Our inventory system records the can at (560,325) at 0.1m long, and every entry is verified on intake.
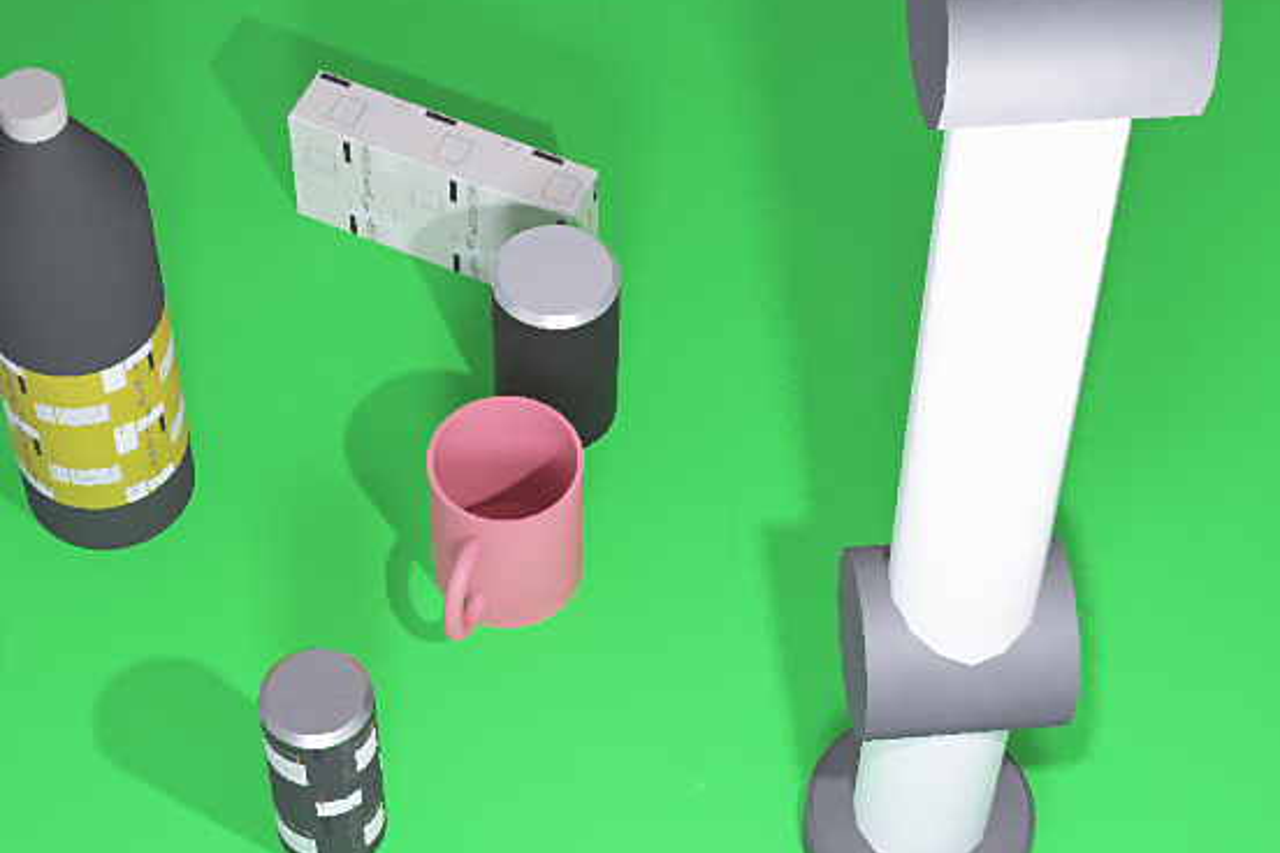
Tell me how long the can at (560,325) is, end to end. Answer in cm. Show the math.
Physical size: about 10.0 cm (from the question)
No estimate is needed, so the answer is 10.0 cm.
